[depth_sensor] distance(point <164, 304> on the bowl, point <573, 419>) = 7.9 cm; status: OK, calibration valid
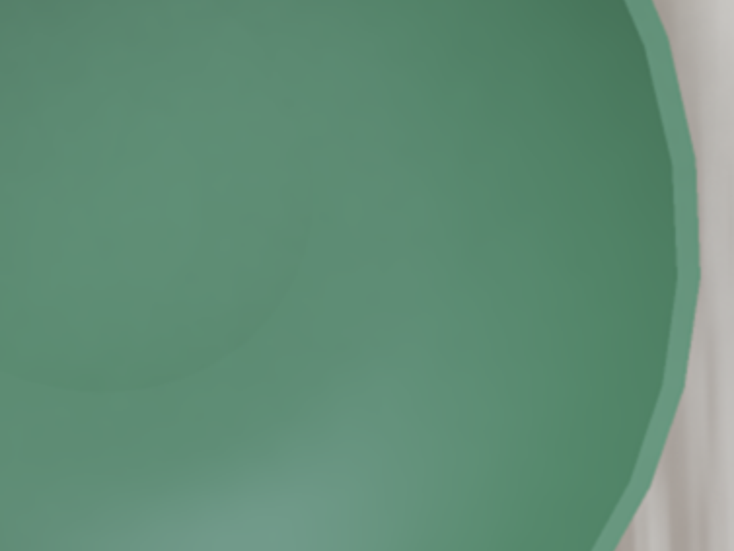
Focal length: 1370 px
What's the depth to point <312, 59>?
23.5 cm
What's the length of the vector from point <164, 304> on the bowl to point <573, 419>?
7.9 cm
